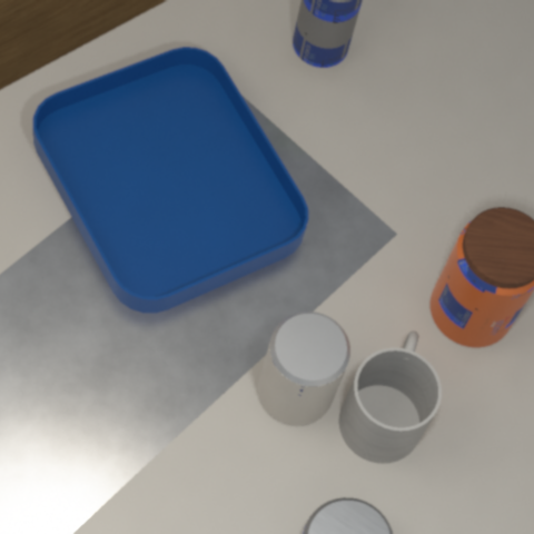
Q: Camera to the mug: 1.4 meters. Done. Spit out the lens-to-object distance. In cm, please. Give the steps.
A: Depth = 140.0 cm (from the question)
No estimate is needed, so the answer is 140.0 cm.
